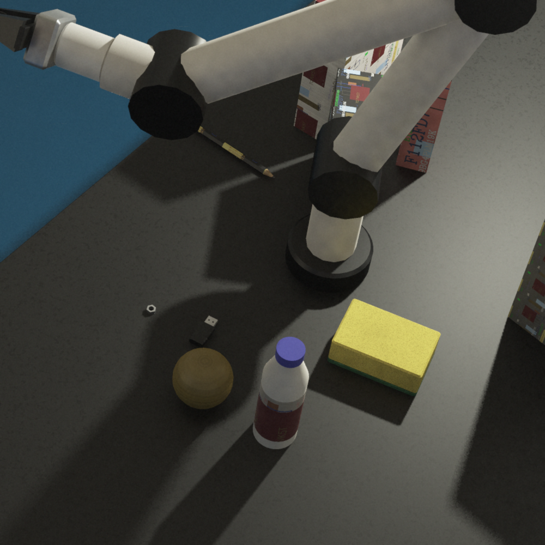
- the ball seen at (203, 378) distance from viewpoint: 1.6 metres
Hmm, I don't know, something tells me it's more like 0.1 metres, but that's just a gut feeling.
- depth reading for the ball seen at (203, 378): 1.6 metres
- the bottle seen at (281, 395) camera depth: 1.5 metres
